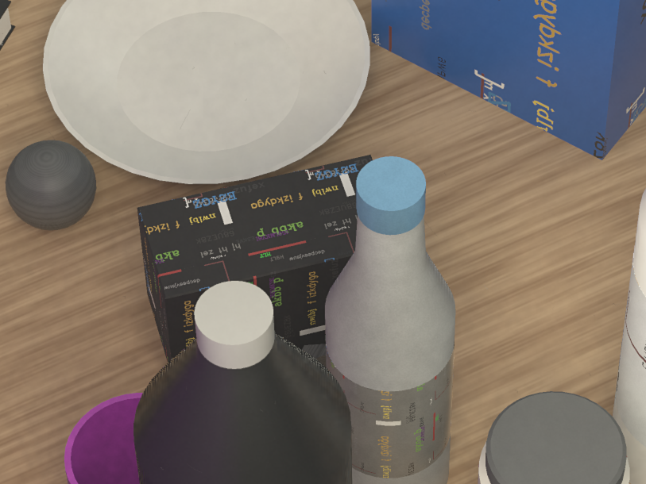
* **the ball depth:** 139cm
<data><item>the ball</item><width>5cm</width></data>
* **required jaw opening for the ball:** 5cm
